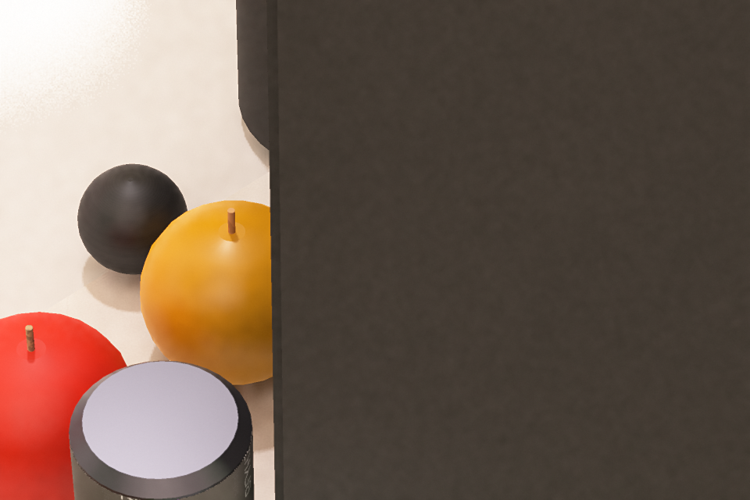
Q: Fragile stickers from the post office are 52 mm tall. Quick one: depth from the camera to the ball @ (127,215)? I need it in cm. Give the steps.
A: True span: about 3.1 cm
Edges: (88, 187), (157, 237)
Apparent span = sqrt((157 - 88)^2 + (237 - 187)^2) = 85 px
Focal length: about 3040 px
Depth = focal length * true span / apparent span = 3040 * 3.1 / 85 = 110.9 cm
